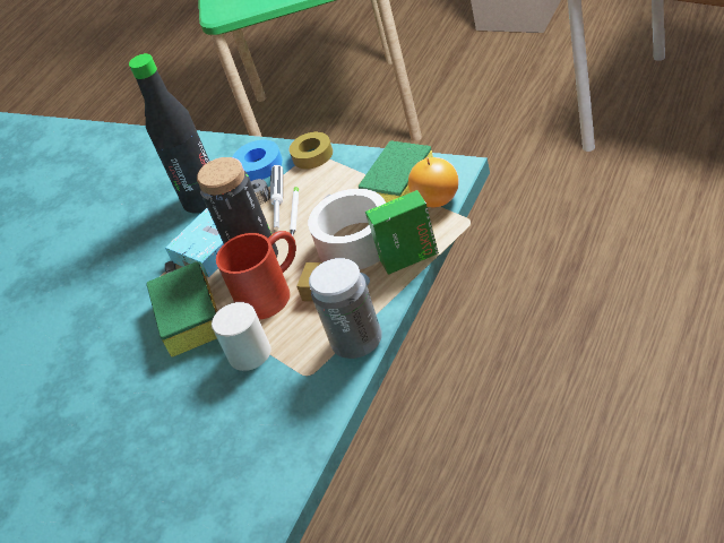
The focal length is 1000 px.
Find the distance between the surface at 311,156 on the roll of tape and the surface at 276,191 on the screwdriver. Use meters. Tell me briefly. I'd say 0.08m.
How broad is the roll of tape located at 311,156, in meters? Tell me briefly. I'd put it at 0.06m.
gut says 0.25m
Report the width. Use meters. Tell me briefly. About 0.06m across.
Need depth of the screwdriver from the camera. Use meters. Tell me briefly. Estimated at 1.35m.
